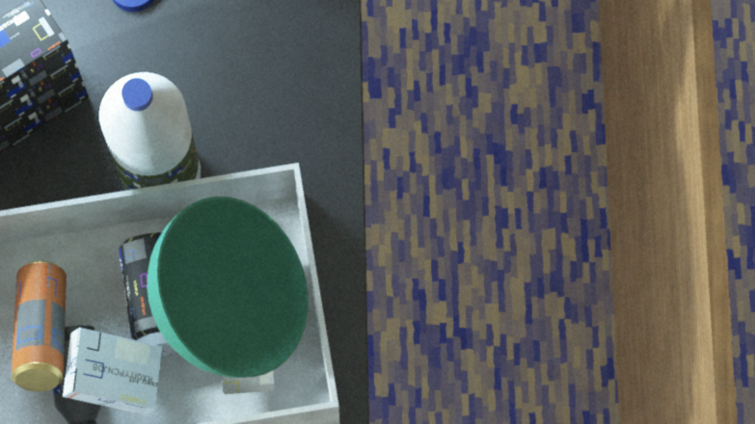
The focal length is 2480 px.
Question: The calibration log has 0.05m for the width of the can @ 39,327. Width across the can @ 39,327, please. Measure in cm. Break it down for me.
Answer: True size = 5.0 cm, as given
No estimate is needed, so the answer is 5.0 cm.
